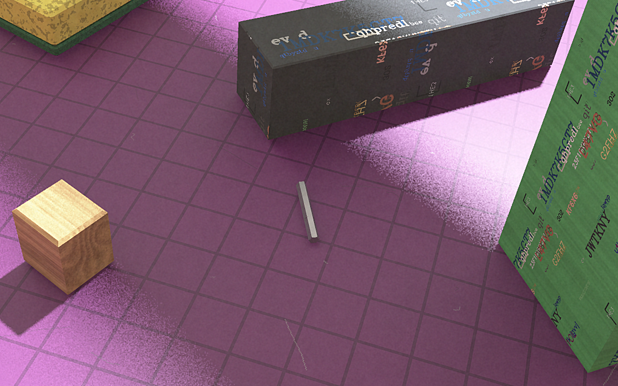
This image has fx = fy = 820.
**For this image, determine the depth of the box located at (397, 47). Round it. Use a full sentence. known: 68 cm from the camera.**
Along the camera's viewing axis, the box located at (397, 47) is 68 cm out.

